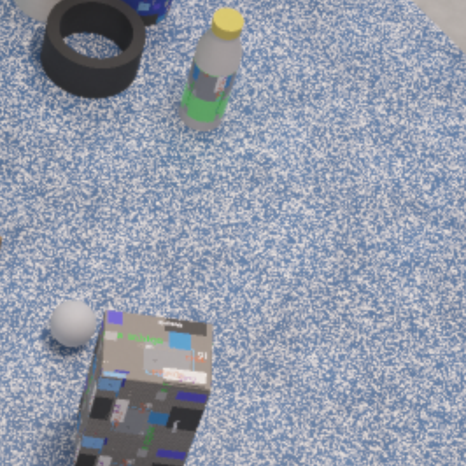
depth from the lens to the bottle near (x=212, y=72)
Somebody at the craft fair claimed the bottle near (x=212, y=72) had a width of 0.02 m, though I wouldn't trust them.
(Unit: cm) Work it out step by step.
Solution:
True size ≈ 4.4 cm
Edge pixels: (191, 62), (235, 76)
Apparent size = √((235 − 191)² + (76 − 62)²) = 46 px
Focal length ≈ 2000 px
Distance = focal length × true size / apparent size = 2000 × 4.4 / 46 = 191.3 cm
